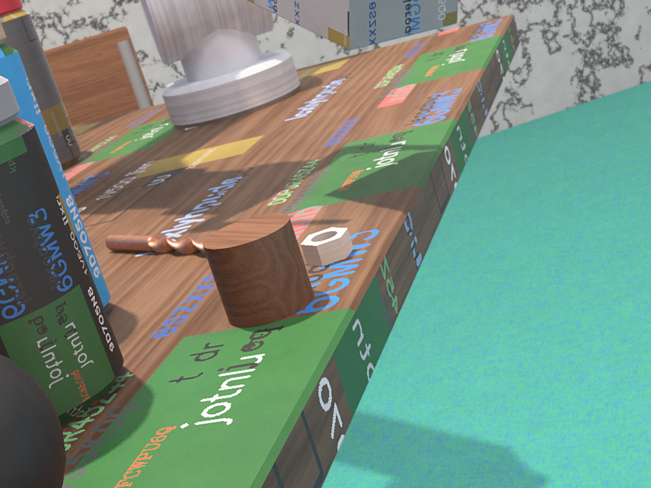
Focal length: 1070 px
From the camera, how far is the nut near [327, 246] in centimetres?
Measured from the camera, the nut near [327, 246] is 47 cm away.
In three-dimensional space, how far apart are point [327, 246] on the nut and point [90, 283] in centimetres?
Point [327, 246] on the nut and point [90, 283] are 11.4 cm apart.
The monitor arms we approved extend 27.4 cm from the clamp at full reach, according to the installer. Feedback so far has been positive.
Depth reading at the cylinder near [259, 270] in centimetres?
The cylinder near [259, 270] is at a depth of 41.8 cm.
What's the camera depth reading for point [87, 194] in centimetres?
Point [87, 194] is at a depth of 79.1 cm.
